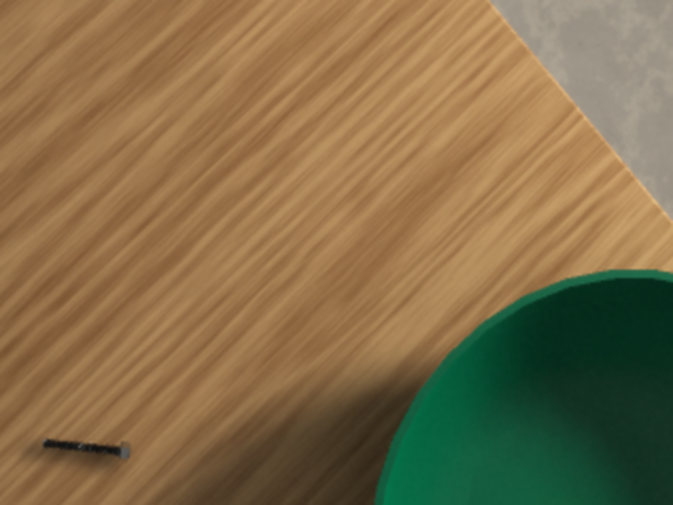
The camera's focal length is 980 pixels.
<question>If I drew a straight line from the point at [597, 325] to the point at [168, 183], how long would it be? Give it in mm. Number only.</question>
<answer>164</answer>
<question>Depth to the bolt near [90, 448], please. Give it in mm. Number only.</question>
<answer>331</answer>
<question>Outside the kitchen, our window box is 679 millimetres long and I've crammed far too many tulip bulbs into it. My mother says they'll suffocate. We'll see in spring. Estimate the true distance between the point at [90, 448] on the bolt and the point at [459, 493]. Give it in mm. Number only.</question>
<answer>139</answer>
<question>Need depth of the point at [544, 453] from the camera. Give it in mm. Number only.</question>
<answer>381</answer>
